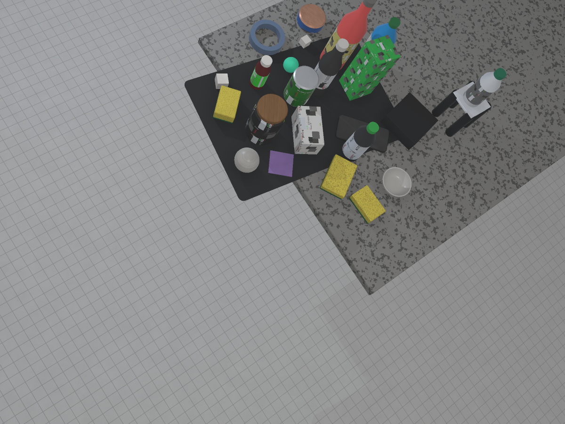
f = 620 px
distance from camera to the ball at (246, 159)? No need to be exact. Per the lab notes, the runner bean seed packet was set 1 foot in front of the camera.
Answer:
5 feet
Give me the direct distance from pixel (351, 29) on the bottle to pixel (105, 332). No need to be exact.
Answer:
4 feet
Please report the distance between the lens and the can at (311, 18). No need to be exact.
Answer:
6 feet
